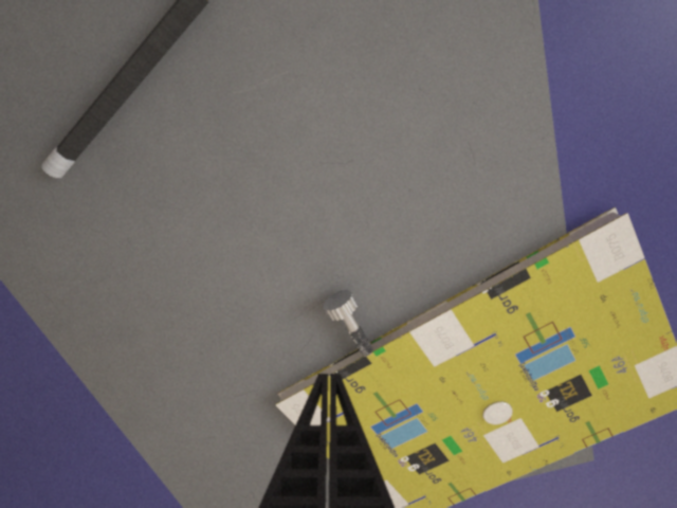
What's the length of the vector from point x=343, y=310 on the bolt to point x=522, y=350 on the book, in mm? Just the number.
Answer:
118
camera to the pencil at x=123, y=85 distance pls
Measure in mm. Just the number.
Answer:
183
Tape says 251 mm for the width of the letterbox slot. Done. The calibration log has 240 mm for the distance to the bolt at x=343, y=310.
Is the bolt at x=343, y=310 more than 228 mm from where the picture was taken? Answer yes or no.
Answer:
yes
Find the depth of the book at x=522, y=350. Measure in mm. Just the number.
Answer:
267
